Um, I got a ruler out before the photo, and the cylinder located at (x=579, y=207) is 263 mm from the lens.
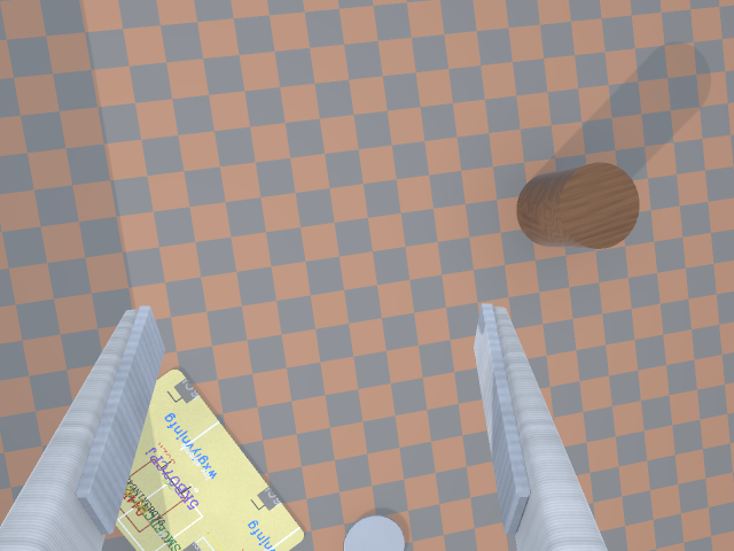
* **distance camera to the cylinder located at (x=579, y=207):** 263 mm
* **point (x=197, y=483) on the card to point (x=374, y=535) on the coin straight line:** 85 mm
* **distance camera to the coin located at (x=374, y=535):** 300 mm
